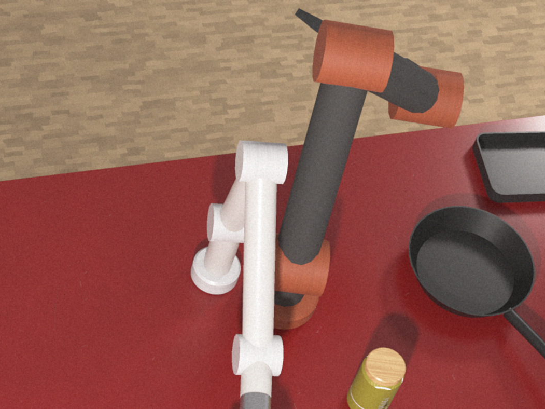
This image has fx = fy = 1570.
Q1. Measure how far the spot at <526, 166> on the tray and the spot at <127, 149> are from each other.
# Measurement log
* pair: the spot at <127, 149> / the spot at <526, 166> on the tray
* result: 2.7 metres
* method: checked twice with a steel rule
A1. 2.7 metres

